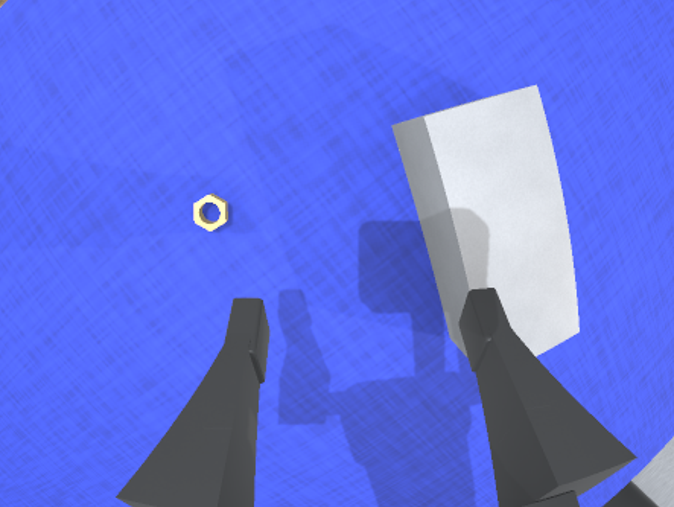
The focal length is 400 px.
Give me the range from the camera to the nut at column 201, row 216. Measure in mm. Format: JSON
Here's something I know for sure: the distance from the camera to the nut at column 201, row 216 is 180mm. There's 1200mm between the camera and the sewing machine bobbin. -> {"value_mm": 180}
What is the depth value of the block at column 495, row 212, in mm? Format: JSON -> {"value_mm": 151}
